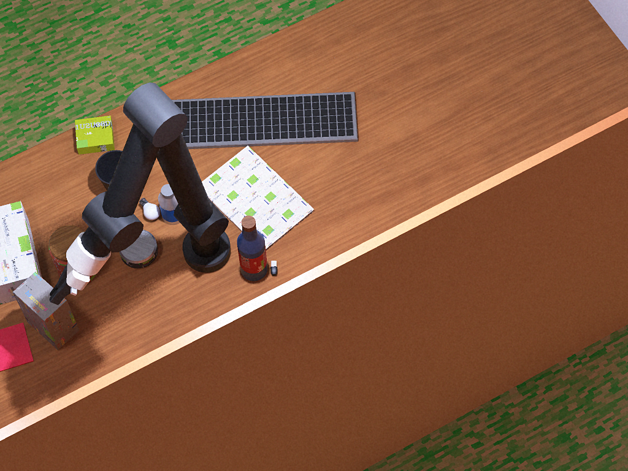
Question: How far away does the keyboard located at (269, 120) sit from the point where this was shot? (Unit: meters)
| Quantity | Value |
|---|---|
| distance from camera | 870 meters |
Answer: I think there's been a mix-up: it looks like 3.35 meters, not 870 meters.

